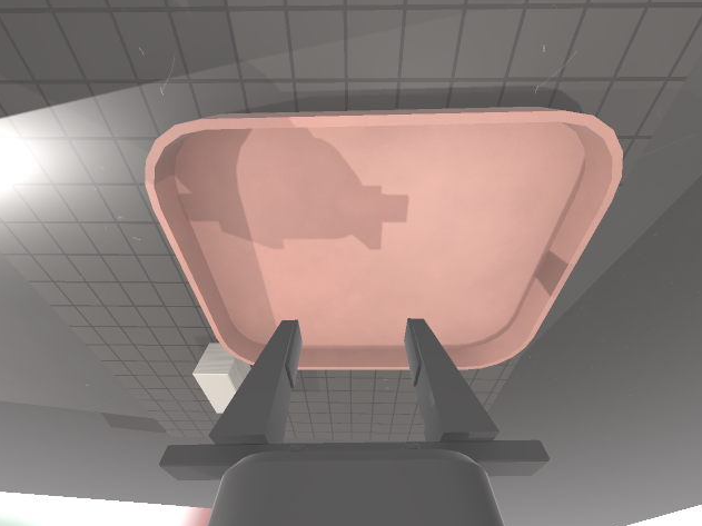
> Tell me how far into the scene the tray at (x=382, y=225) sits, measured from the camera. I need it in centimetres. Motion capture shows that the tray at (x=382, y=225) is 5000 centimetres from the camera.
I think there's been a mix-up: it looks like 16.7 centimetres, not 5000 centimetres.
